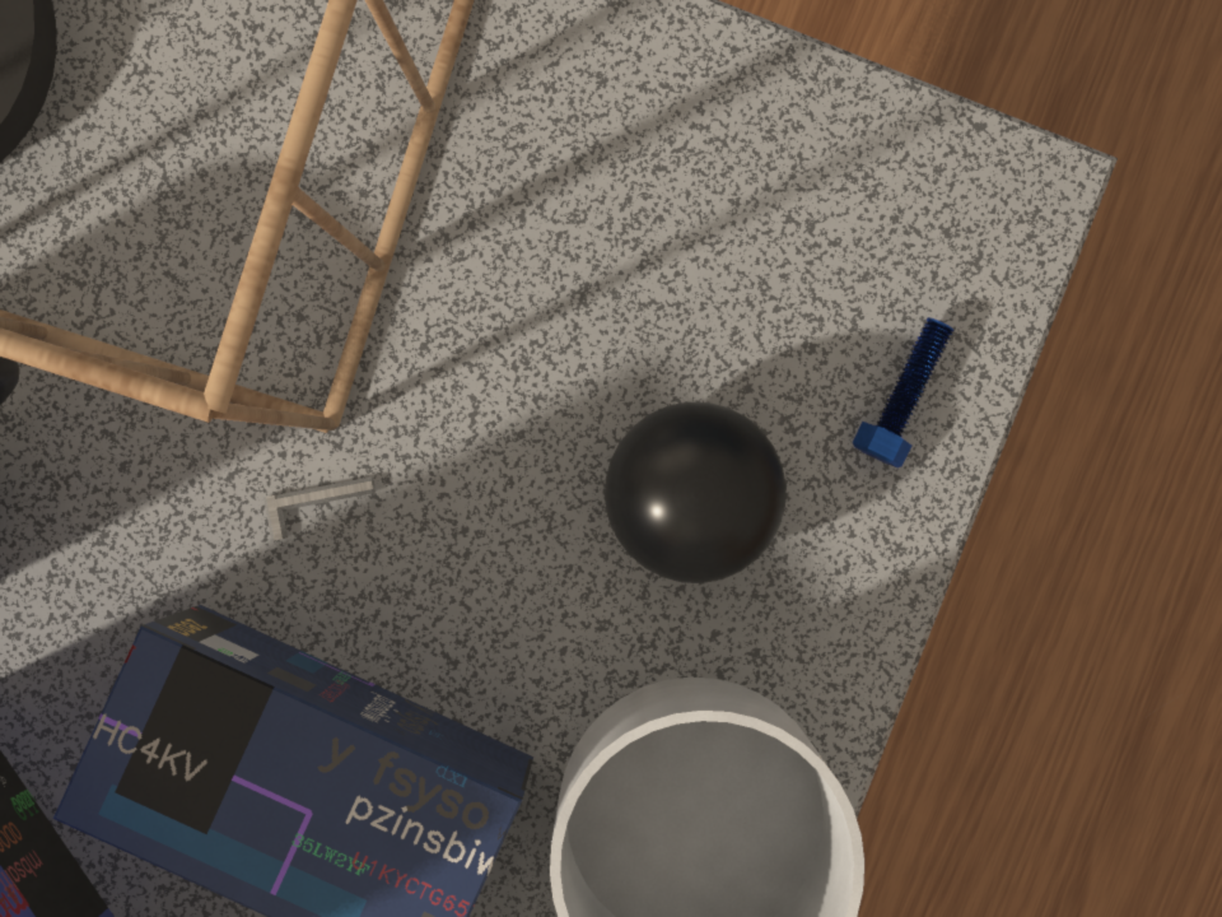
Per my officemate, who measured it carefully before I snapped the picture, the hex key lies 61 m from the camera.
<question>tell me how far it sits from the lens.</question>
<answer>That 61 m doesn't fit this picture. I'd estimate 61 cm.</answer>
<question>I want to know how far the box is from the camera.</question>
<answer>53 cm.</answer>
